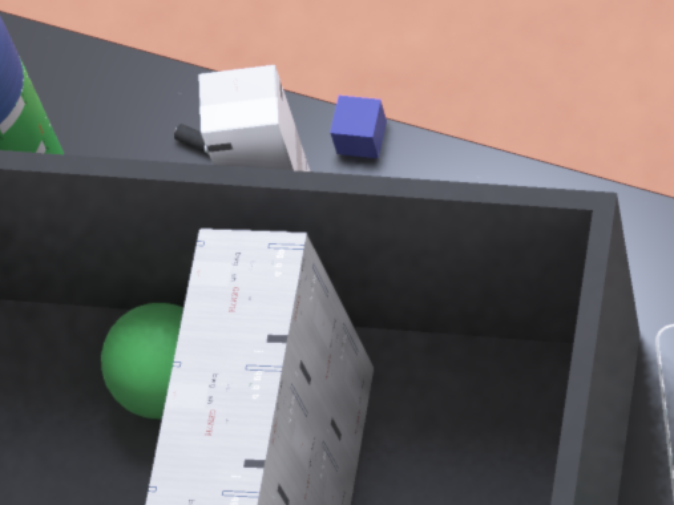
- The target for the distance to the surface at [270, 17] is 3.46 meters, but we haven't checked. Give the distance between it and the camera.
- ~3 meters
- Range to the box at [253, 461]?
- ~1.78 meters
